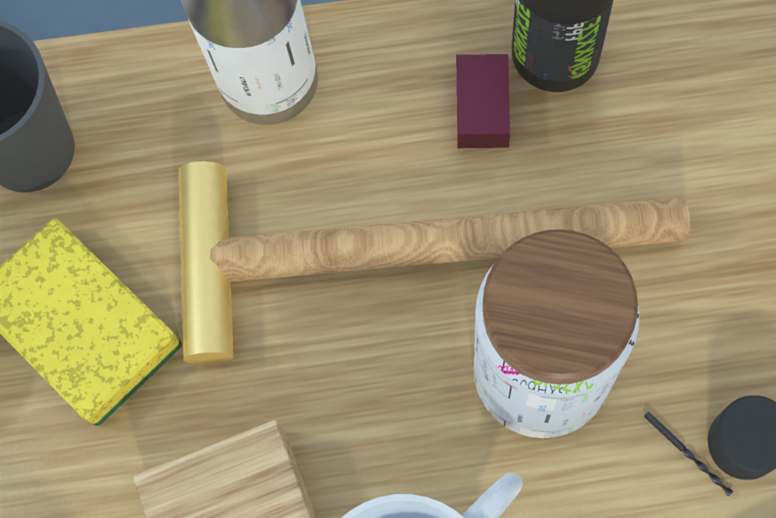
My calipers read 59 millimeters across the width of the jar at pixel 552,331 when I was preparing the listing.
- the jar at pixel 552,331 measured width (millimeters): 59
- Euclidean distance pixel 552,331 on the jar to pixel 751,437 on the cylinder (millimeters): 128
